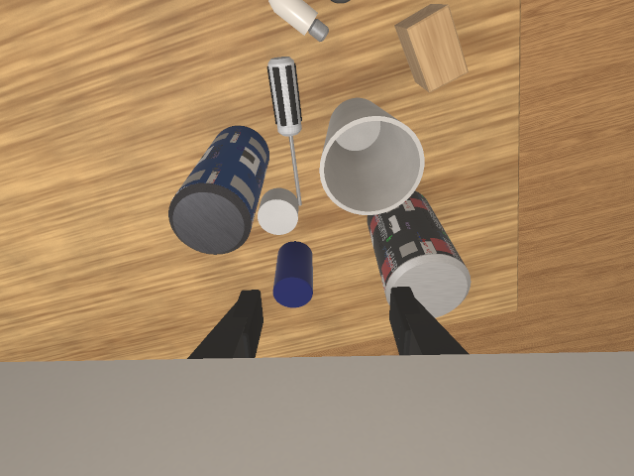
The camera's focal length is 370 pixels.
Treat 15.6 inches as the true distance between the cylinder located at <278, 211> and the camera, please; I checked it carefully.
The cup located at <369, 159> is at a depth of 14.4 inches.
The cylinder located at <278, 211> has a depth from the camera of 15.6 inches.
